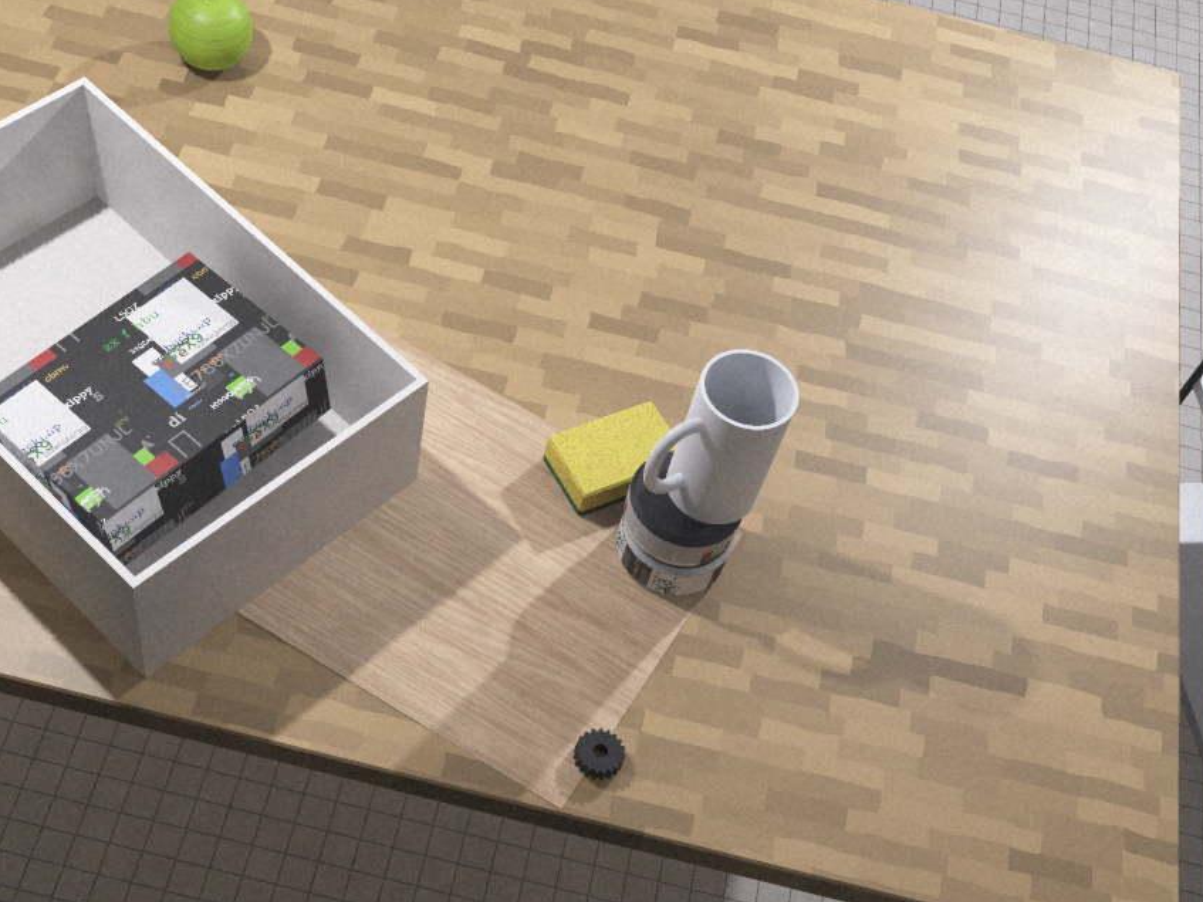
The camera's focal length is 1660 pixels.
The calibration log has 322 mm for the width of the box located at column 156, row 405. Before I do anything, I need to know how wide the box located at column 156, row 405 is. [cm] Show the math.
True size = 32.2 cm (given)
Answer: 32.2 cm
